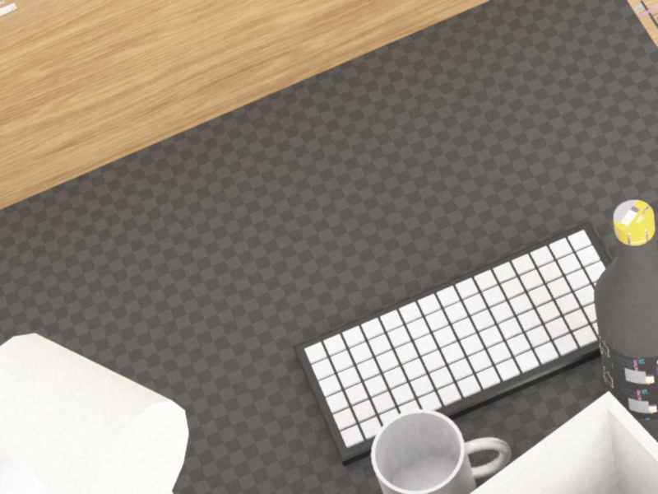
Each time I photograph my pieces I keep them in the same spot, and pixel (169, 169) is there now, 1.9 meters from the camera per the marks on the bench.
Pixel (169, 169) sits 1.9 meters from the camera.
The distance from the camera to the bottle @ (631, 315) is 1.48 meters.
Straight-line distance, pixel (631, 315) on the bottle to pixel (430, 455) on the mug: 0.27 meters.
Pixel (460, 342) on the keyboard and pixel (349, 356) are 0.1 meters apart.
